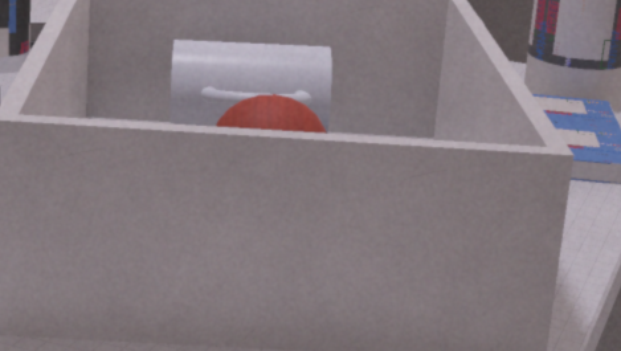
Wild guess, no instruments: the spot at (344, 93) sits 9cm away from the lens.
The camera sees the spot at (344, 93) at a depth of 114cm.
